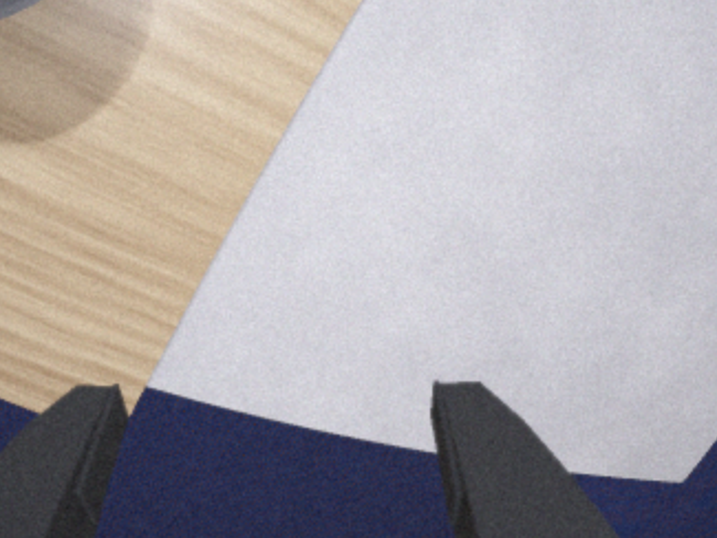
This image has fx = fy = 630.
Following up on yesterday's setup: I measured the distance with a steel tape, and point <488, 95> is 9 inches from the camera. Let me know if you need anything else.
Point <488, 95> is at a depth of 9 inches.
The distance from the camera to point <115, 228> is 8.4 inches.
